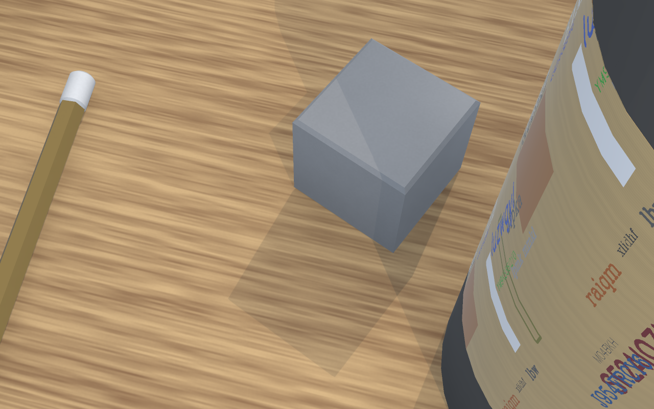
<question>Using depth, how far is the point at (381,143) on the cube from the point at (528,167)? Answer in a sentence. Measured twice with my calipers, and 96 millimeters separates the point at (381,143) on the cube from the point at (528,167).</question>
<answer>I get 96 millimeters.</answer>
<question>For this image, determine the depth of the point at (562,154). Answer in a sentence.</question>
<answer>That's 137 millimeters.</answer>
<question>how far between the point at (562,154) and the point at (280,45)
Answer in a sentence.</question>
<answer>It comes to 197 millimeters.</answer>
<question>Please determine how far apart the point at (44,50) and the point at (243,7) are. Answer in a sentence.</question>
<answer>It comes to 76 millimeters.</answer>
